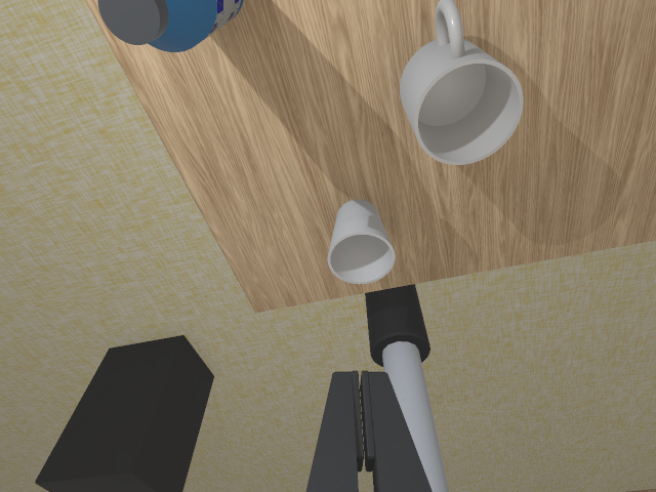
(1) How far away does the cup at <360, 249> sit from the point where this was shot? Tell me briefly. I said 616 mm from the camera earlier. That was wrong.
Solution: Looks like 457 mm.
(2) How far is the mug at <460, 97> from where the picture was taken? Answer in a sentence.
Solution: It's 377 mm away.
